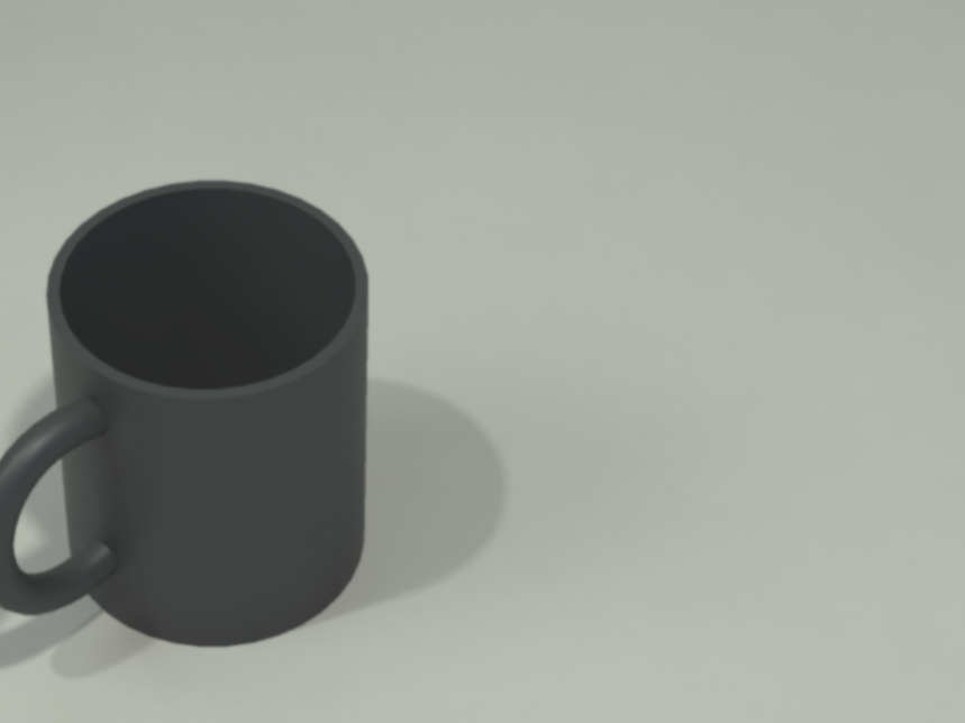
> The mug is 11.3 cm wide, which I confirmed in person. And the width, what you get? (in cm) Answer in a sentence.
You said it's 11.3 cm.
